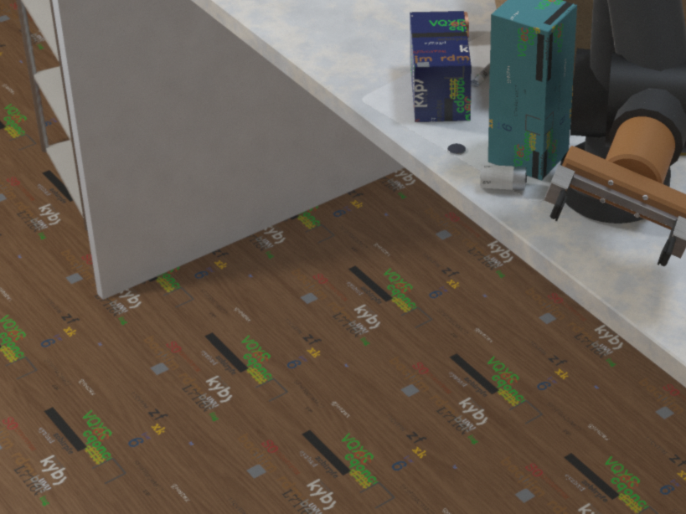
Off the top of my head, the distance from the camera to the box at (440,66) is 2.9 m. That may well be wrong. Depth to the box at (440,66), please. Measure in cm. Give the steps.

Real size: about 6.9 cm
Opposite edges: (410, 67), (470, 65)
Size in the image = sqrt((470 - 410)^2 + (67 - 65)^2) = 60 px
Focal length: about 1700 px
Distance from the camera = focal length * real size / size in the image = 1700 * 6.9 / 60 = 195.5 cm
